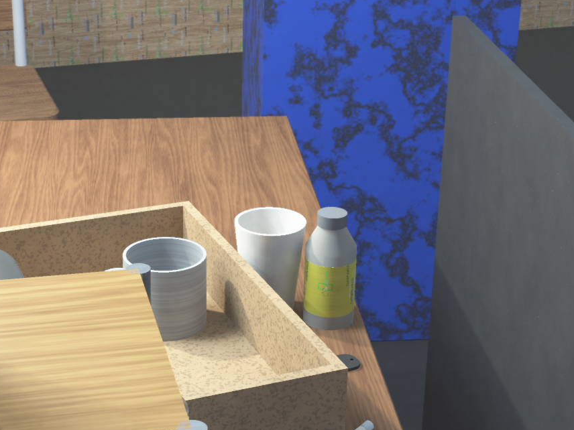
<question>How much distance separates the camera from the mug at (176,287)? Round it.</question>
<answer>124 cm or so.</answer>
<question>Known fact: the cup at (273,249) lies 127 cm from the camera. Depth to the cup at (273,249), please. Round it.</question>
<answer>That's 127 cm.</answer>
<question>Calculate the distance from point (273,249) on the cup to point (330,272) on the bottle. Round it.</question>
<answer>It comes to 6 cm.</answer>
